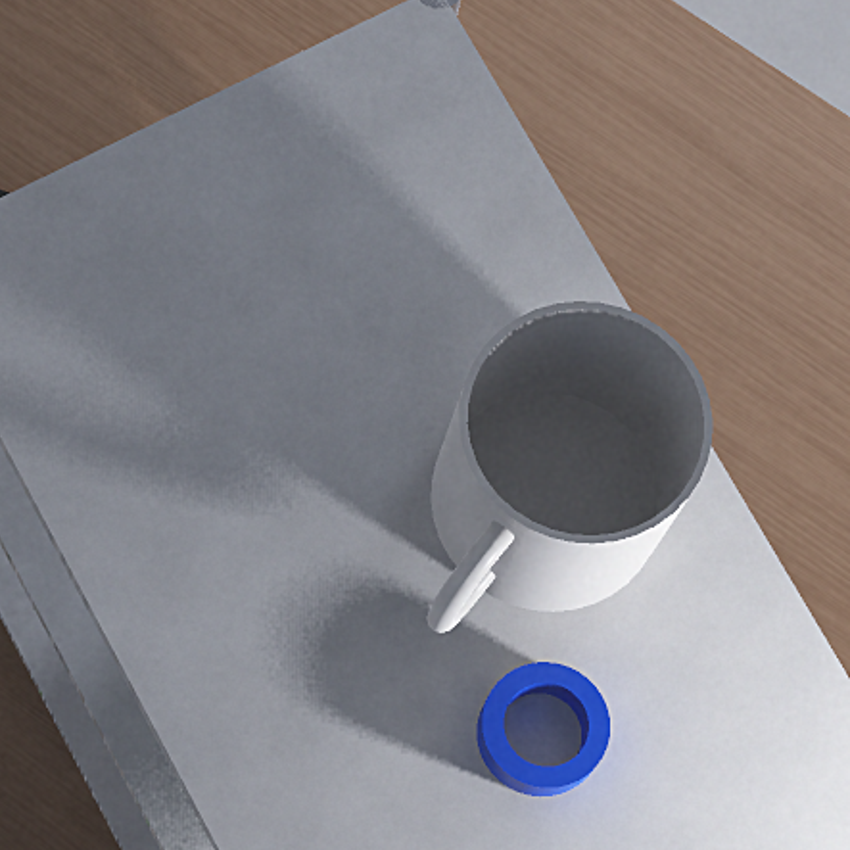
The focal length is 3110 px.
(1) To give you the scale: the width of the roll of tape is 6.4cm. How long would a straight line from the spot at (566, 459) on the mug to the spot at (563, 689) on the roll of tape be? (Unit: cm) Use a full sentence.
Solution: The vector from the spot at (566, 459) on the mug to the spot at (563, 689) on the roll of tape has a length of 11.8 cm.
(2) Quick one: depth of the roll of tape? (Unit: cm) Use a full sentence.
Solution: The z-distance from the camera to the roll of tape is 146.4 cm.
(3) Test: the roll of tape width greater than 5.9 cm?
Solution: Yes
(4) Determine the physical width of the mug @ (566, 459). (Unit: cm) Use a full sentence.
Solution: For the mug @ (566, 459), the width is 12.3 cm.
